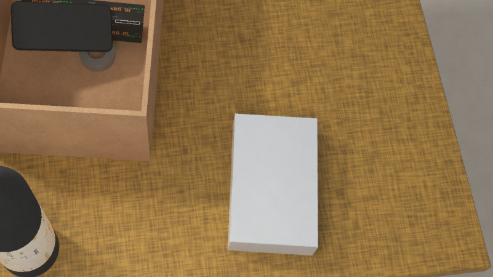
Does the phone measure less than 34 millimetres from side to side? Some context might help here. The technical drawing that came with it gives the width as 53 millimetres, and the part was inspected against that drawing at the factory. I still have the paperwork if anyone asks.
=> No
